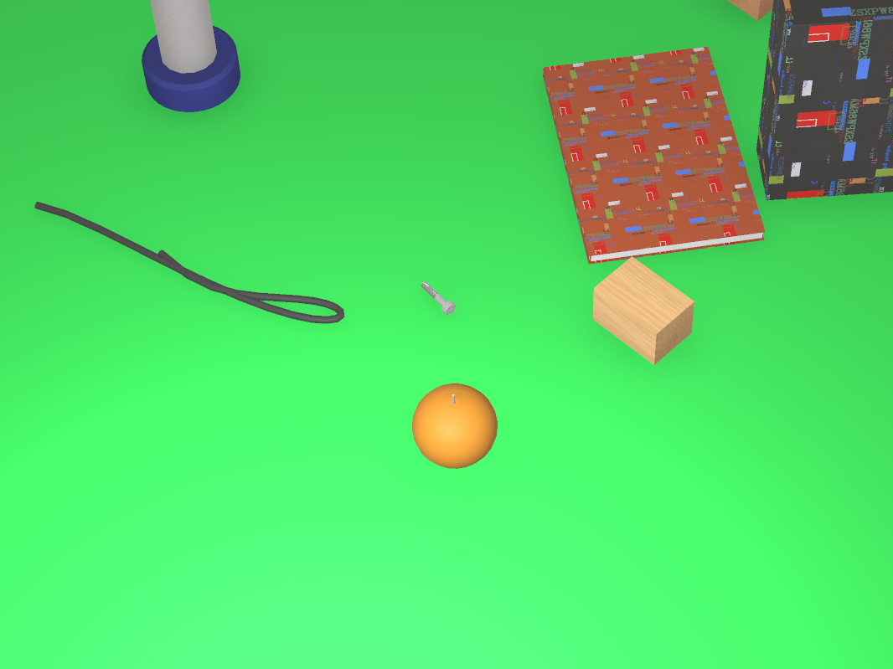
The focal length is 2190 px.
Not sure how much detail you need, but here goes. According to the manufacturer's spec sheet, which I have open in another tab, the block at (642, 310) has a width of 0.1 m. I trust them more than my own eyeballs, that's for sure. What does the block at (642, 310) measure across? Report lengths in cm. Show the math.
Actual size = 10.0 cm (your figure)
Answer: 10.0 cm
